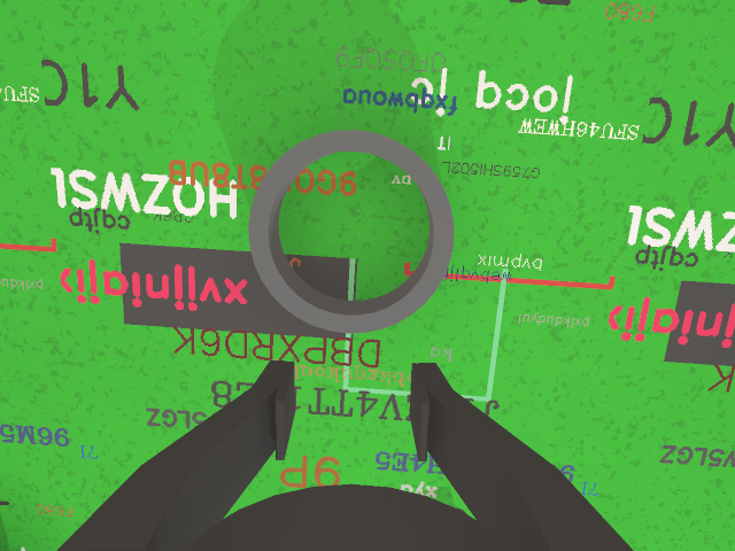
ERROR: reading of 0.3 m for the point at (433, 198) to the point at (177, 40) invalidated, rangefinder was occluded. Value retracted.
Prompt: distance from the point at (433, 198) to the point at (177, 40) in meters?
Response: 0.14 m.

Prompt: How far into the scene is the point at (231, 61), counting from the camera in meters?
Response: 0.242 m.

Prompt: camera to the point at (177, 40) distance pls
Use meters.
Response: 0.24 m.

